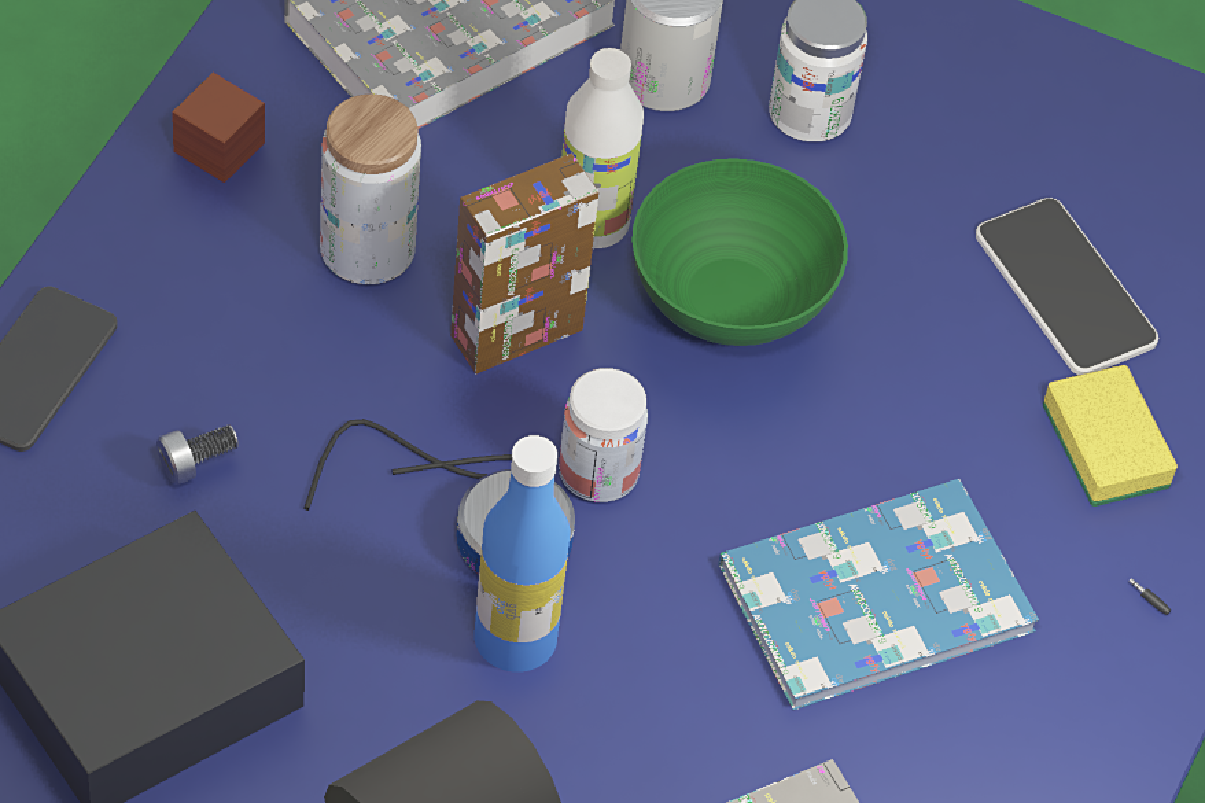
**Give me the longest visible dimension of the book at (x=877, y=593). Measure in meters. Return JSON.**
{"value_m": 0.2}

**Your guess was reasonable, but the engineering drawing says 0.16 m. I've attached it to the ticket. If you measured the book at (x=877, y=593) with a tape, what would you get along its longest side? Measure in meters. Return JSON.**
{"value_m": 0.16}

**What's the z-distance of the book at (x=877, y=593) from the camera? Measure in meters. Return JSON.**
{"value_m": 2.23}

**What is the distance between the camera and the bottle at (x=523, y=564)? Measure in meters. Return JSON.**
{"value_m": 2.12}

